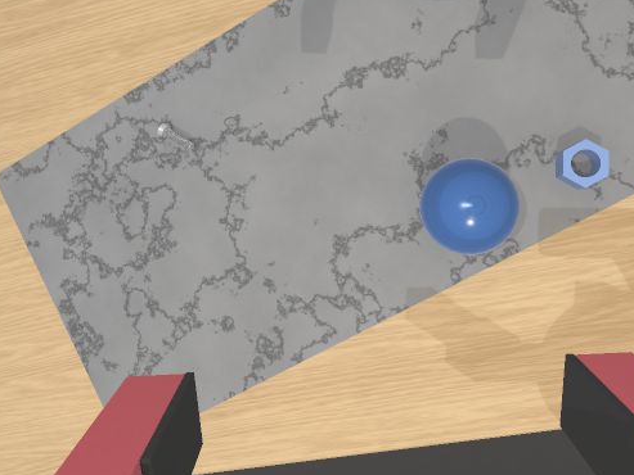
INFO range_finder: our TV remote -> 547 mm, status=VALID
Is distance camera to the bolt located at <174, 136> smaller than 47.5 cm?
Yep.
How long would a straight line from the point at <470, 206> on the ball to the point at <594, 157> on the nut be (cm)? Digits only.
9.9
